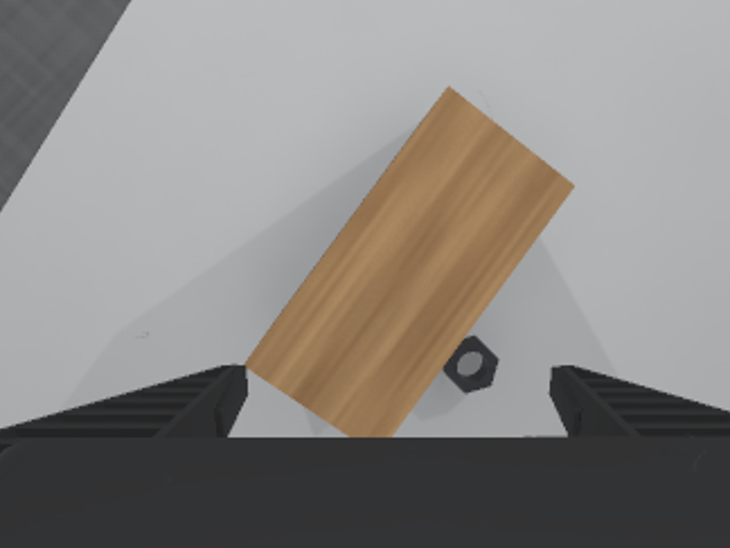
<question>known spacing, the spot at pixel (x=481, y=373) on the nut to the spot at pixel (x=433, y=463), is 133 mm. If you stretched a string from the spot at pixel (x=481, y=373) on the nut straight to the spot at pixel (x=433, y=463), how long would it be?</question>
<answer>133 mm</answer>
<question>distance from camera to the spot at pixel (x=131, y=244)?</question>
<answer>175 mm</answer>
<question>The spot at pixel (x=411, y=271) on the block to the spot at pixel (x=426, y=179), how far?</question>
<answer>21 mm</answer>
